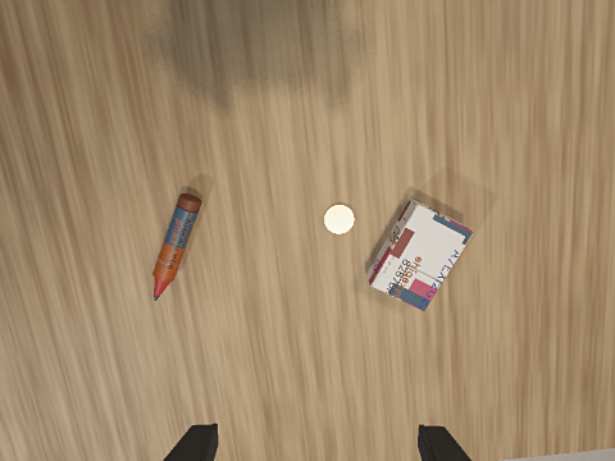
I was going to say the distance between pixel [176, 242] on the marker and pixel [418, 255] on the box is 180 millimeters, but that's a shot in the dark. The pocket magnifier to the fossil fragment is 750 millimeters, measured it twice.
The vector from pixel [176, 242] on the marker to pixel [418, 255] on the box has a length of 173 millimeters.
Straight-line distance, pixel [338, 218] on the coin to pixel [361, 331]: 95 millimeters.
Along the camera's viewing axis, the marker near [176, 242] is 350 millimeters out.
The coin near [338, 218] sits 360 millimeters from the camera.
